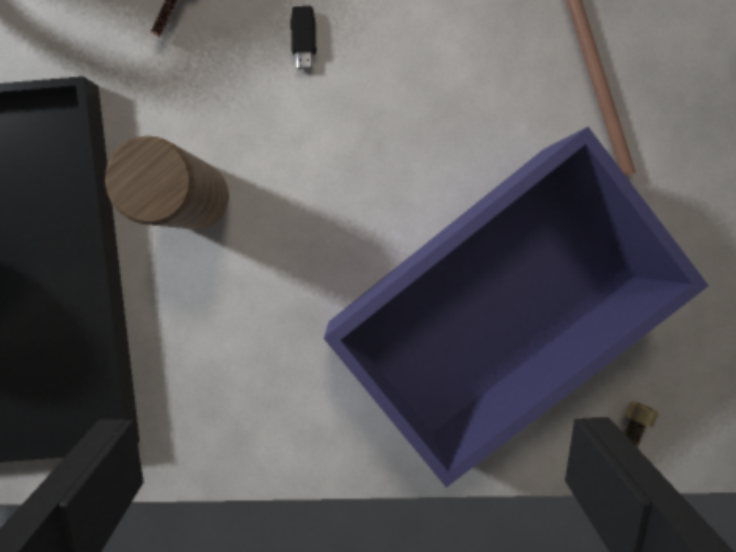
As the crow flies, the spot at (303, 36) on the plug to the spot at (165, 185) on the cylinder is 10 cm.
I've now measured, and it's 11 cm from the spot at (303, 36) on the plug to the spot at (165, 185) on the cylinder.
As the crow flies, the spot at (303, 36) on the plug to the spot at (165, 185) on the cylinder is 11 cm.
